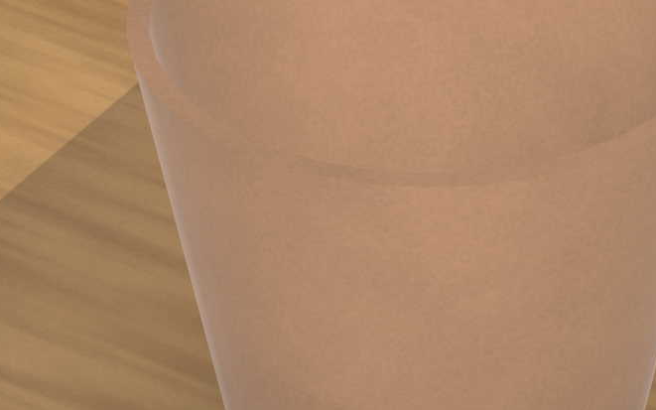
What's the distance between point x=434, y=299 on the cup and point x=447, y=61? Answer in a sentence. The segment joining point x=434, y=299 on the cup and point x=447, y=61 has a length of 7 centimetres.
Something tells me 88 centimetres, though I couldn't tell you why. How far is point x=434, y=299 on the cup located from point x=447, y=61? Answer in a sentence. From point x=434, y=299 on the cup to point x=447, y=61 it is 7 centimetres.
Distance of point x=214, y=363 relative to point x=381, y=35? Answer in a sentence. The straight-line distance between point x=381, y=35 and point x=214, y=363 is 5.5 centimetres.
